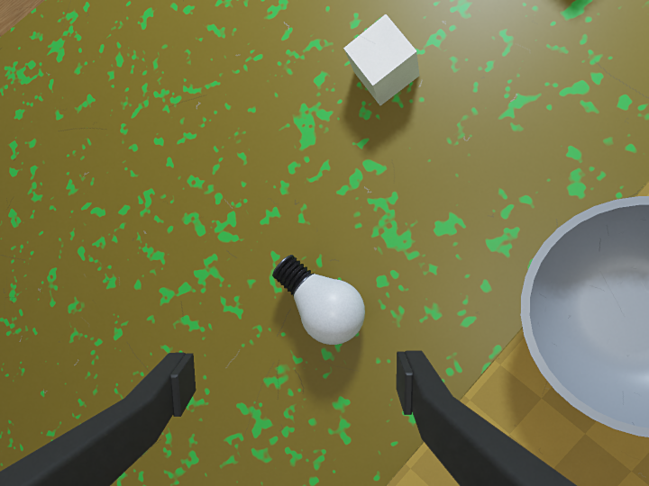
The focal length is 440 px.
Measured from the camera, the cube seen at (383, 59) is 186 millimetres away.
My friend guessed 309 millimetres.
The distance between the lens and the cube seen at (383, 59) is 186 millimetres.
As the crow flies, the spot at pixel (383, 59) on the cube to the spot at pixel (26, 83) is 223 millimetres.
